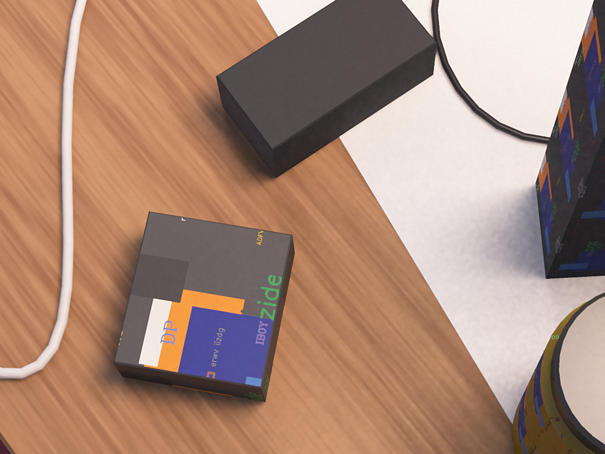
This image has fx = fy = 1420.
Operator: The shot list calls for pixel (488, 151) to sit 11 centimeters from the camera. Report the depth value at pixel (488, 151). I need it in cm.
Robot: 75.1 centimeters.
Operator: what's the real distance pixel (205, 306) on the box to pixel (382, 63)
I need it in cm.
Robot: 15.4 centimeters.
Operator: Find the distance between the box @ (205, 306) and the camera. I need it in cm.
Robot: 69.7 centimeters.
